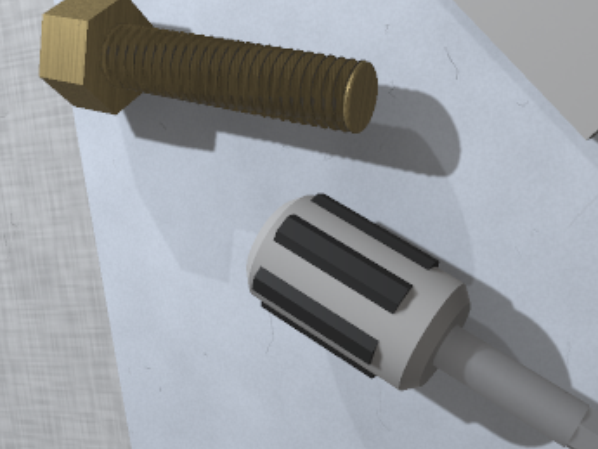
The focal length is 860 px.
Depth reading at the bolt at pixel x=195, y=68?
I'd say 19.3 centimeters.
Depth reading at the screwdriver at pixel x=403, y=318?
17 centimeters.
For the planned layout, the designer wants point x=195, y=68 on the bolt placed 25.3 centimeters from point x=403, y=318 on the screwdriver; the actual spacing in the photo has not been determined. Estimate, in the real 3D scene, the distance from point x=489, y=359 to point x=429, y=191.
The distance is about 4.1 centimeters.
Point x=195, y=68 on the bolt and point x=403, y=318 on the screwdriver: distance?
Straight line: 7.2 centimeters.
